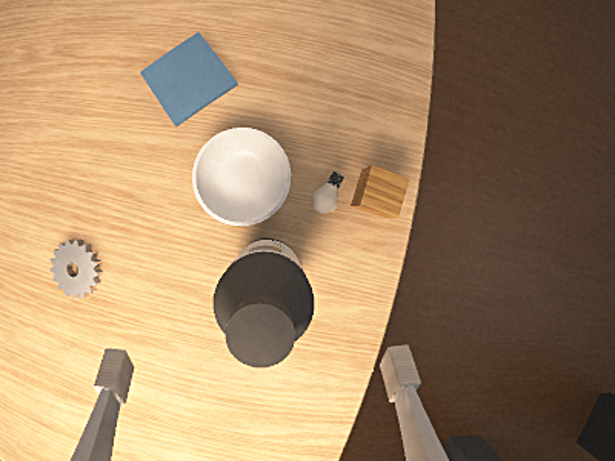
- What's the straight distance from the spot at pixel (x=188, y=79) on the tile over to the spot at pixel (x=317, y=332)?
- Approximately 26.2 centimeters.
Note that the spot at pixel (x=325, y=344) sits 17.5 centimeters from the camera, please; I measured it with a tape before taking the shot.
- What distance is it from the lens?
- 17.5 centimeters.
